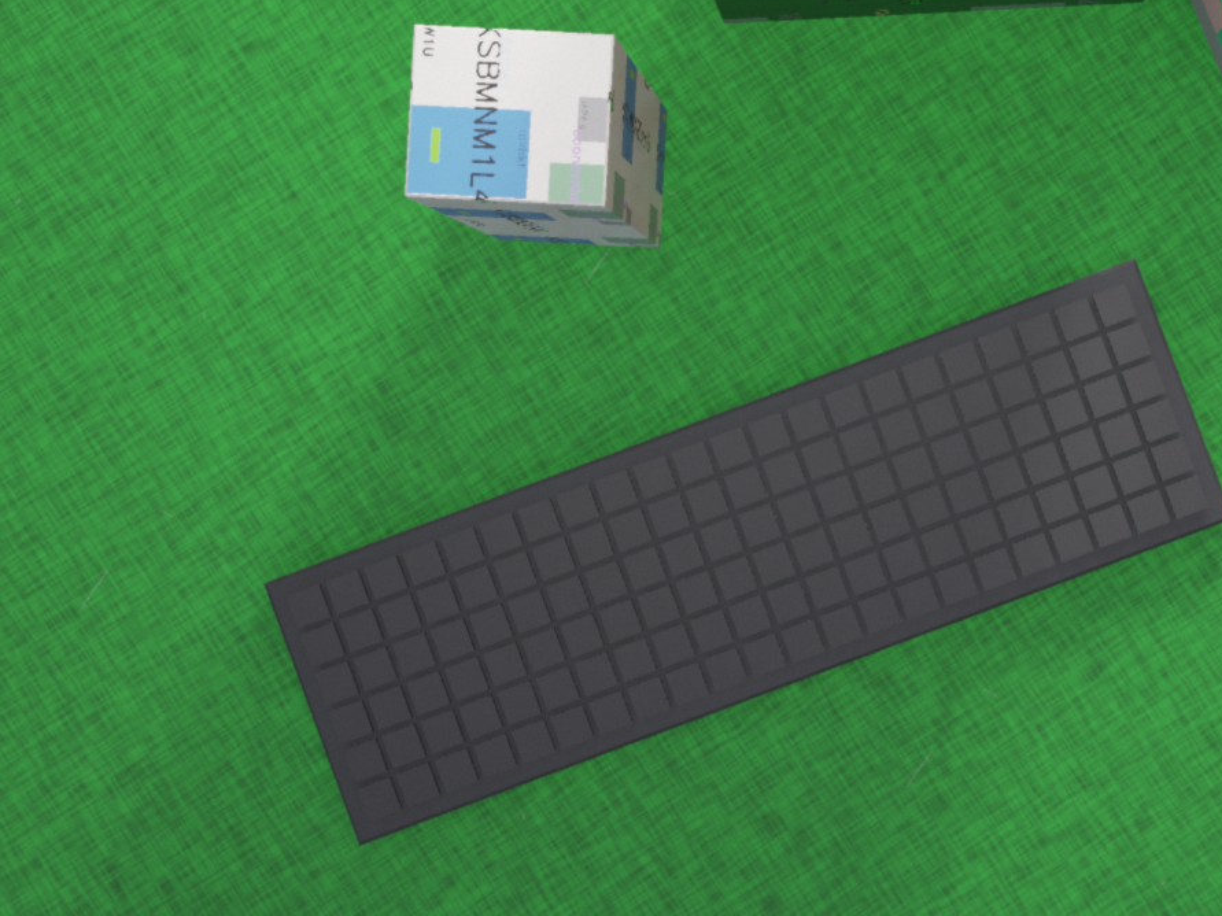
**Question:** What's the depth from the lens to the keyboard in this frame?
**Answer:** About 0.947 metres.

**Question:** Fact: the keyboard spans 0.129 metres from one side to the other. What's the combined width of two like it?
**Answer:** Going by the figure you gave, it's 0.258 metres.

